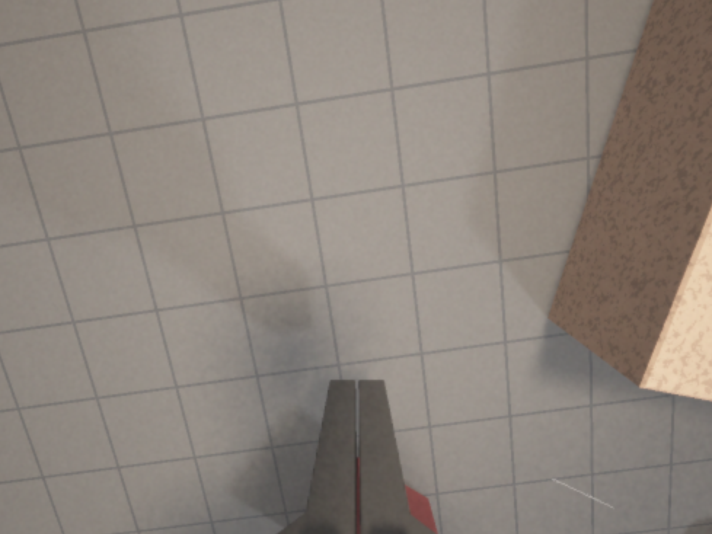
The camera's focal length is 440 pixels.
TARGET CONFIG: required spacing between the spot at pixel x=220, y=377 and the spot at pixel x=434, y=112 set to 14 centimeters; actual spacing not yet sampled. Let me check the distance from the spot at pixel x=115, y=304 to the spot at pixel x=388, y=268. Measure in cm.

~9.5 centimeters.

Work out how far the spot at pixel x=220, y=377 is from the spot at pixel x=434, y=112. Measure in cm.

~11.7 centimeters.

